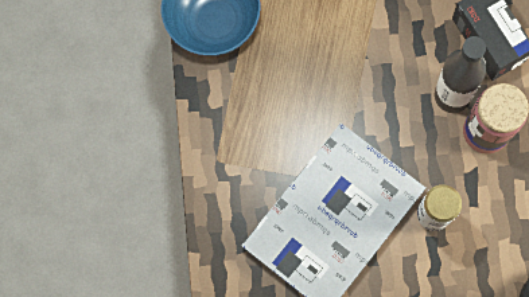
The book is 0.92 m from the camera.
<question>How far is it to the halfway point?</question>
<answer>0.46 m</answer>
